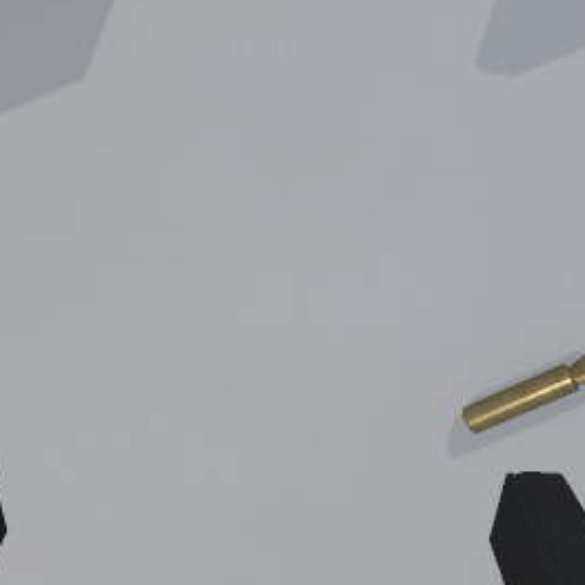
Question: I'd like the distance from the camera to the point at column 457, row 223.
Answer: 21.3 cm

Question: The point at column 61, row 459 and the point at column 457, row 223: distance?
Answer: 18.4 cm

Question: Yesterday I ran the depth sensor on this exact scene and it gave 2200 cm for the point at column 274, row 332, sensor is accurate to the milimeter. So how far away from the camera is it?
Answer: 2200 cm can't be right. It looks like about 23.7 cm.

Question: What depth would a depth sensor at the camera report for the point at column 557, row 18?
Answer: 19.5 cm

